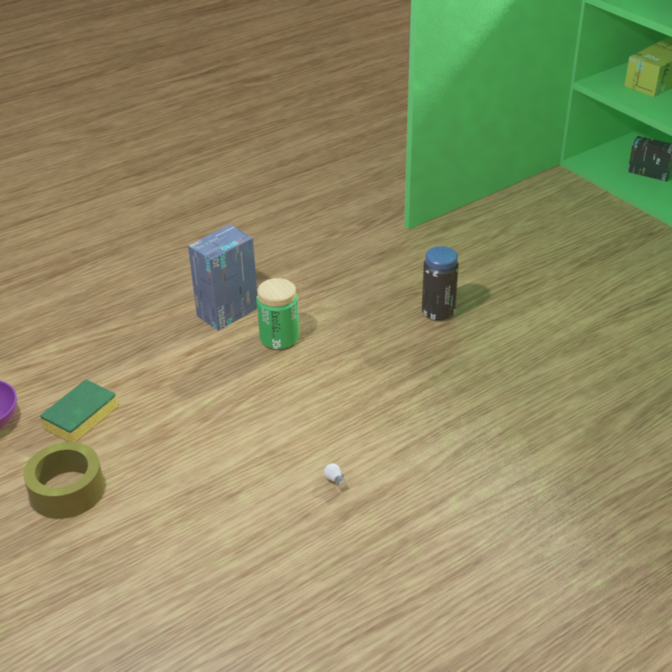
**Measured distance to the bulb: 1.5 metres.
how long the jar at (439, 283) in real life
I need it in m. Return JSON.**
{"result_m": 0.13}

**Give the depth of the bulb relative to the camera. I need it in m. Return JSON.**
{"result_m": 1.5}

